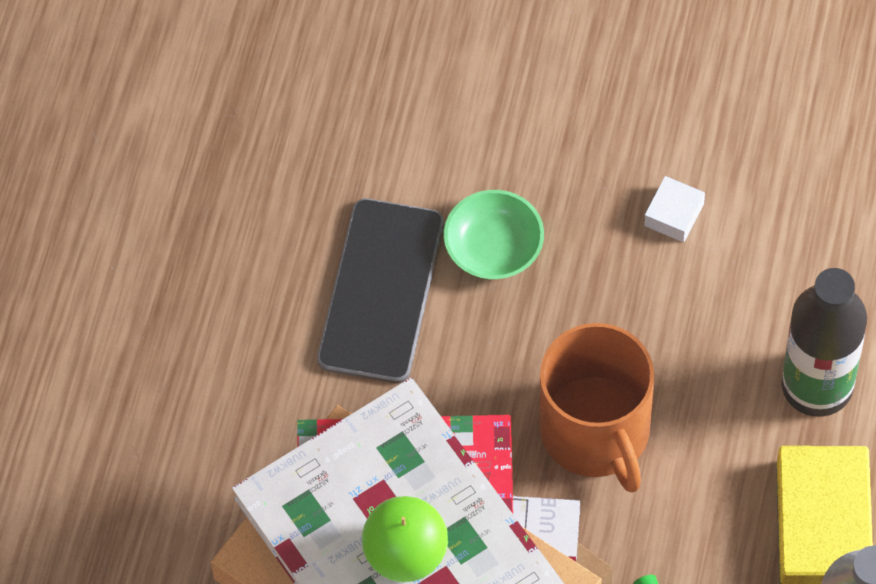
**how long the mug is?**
About 12 centimeters.

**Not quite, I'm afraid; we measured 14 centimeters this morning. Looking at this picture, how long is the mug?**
14 centimeters.

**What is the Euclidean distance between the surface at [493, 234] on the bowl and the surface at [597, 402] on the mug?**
About 19 centimeters.

